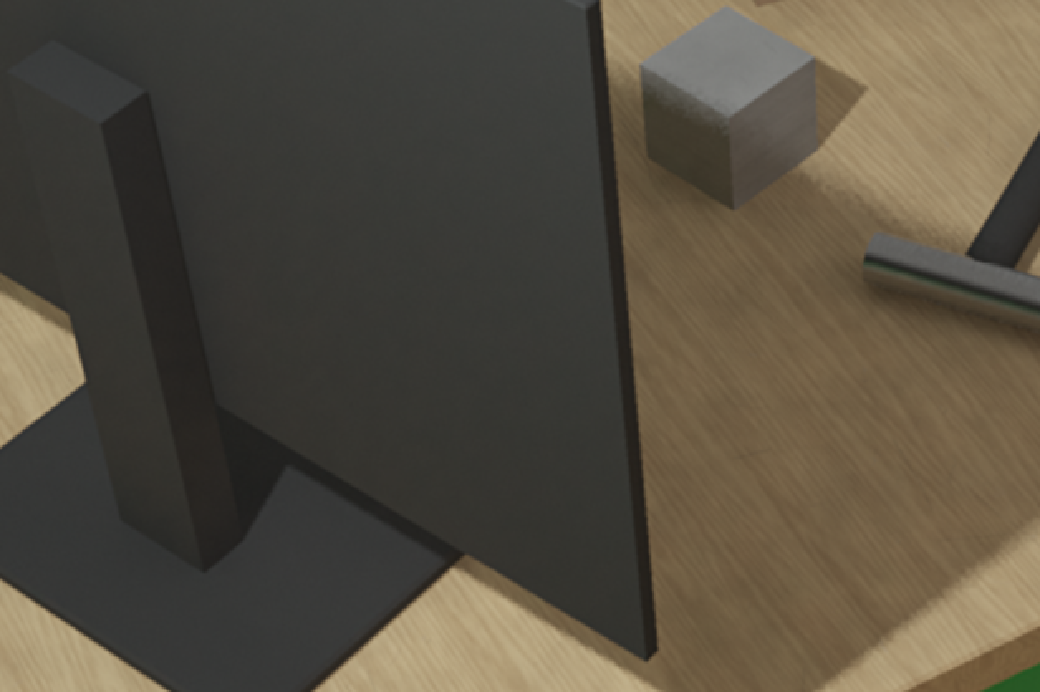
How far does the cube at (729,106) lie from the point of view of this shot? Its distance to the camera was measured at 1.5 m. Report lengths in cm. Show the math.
Distance from the camera: about 150.0 cm (as stated)
There's nothing to calculate: the depth is 150.0 cm.
